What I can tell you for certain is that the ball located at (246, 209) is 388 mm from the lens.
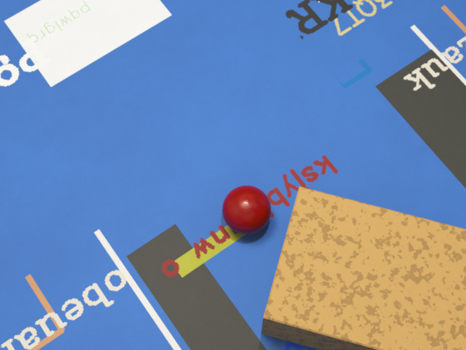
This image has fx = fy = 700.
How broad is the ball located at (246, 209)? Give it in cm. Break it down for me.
Depth ~ 38.8 cm, as given
Endpoints: (229, 226), (263, 192)
Span in the image = sqrt((263 - 229)**2 + (226 - 192)**2) = 48 px
True span = depth * span in the image / focal length = 38.8 * 48 / 700 = 2.7 cm
